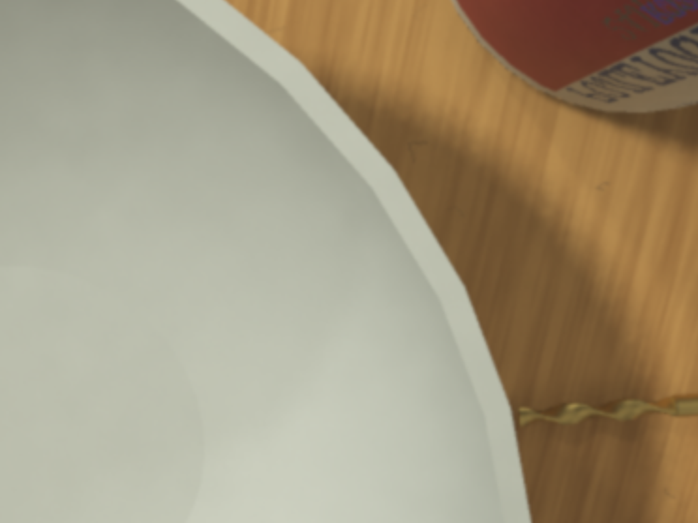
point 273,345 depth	126mm
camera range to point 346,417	119mm
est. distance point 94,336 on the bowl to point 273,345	34mm
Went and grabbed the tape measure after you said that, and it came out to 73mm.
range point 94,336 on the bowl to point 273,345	73mm
